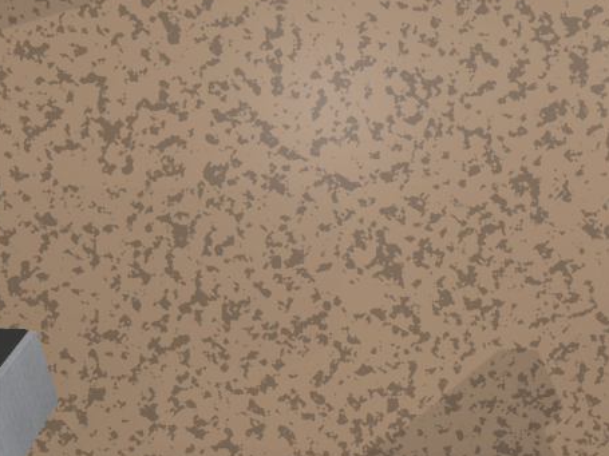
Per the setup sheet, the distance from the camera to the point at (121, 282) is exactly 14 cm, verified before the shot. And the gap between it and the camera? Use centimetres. 14
